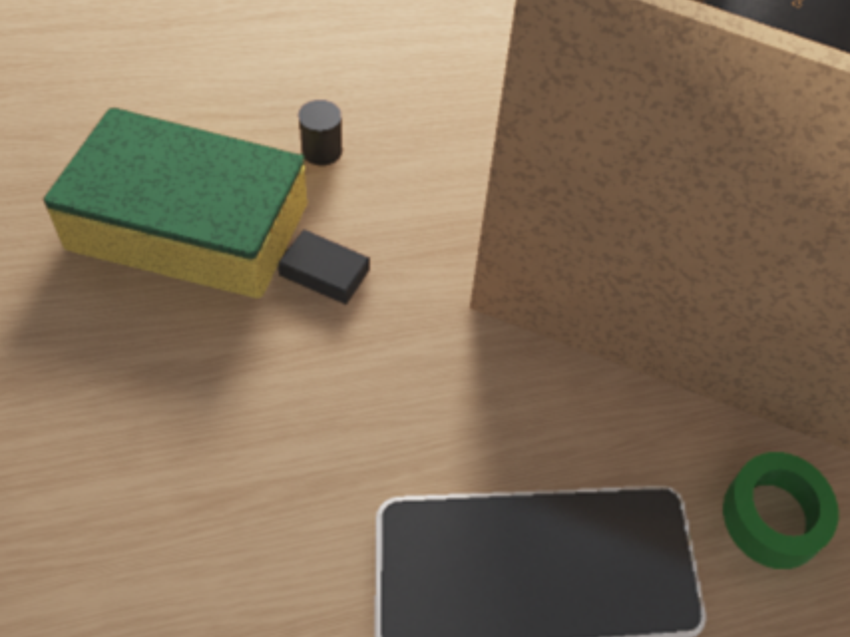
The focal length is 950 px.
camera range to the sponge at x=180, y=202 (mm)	460
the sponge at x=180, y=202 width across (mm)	75
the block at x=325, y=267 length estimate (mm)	42
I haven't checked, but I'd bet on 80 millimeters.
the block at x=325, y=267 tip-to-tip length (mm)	42
